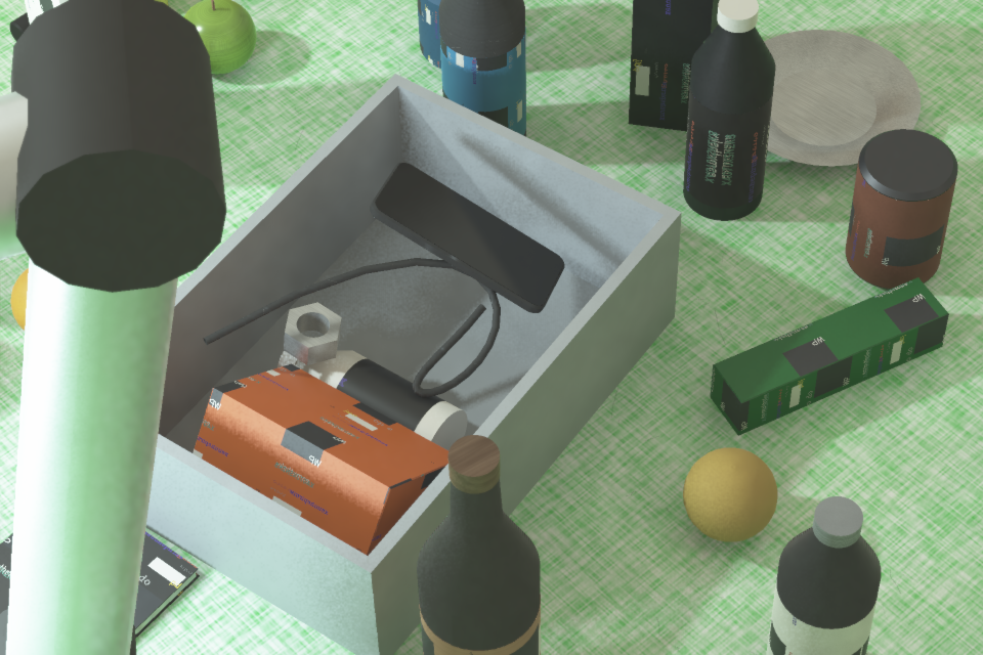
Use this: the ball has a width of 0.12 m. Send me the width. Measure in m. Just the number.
0.12
